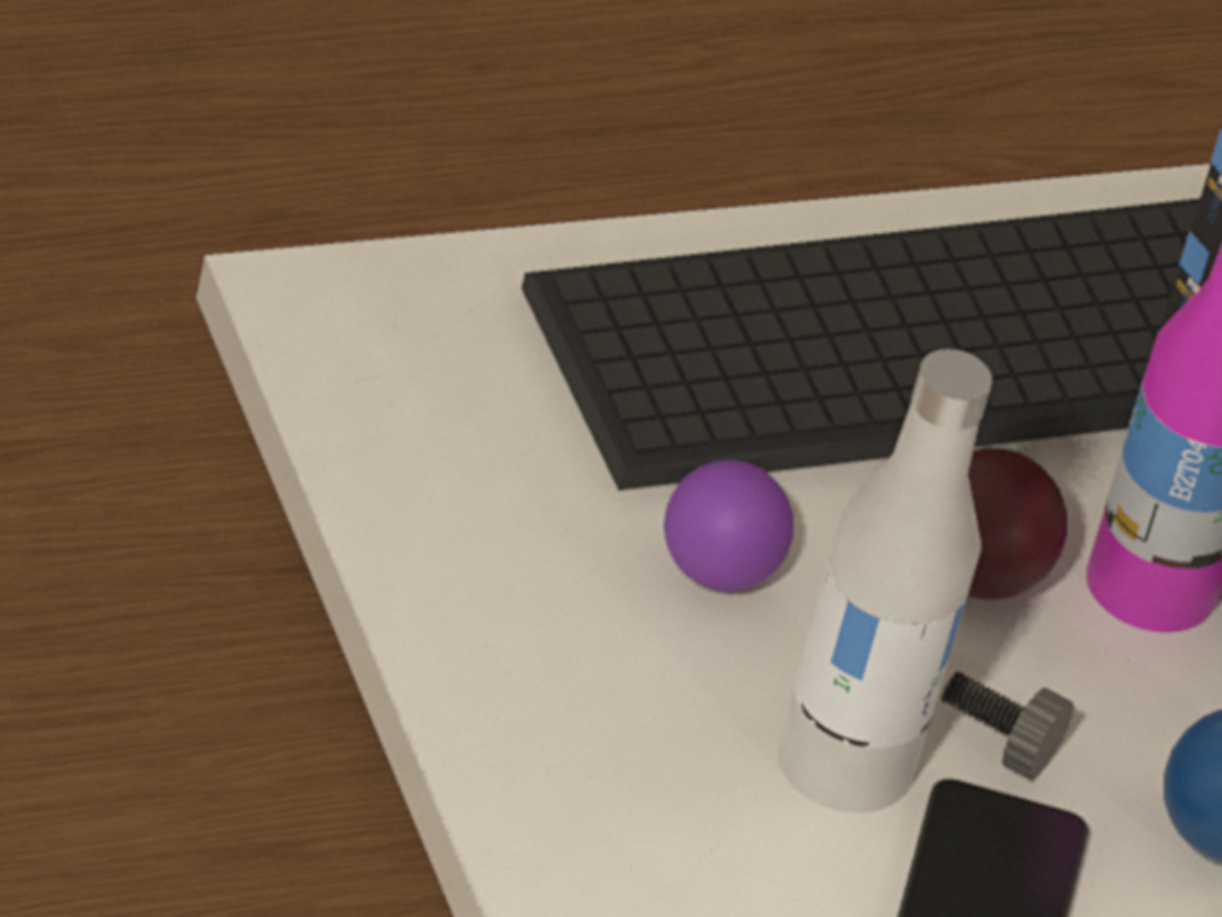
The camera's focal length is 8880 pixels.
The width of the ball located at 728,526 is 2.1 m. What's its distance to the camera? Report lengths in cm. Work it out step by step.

2.1 m can't be right, so I'll go by the picture.
True size: about 5.5 cm
Endpoints: (664, 526), (792, 526)
Size in the image = 792 - 664 = 128 px
Depth = focal length * true size / size in the image = 8880 * 5.5 / 128 = 381.6 cm
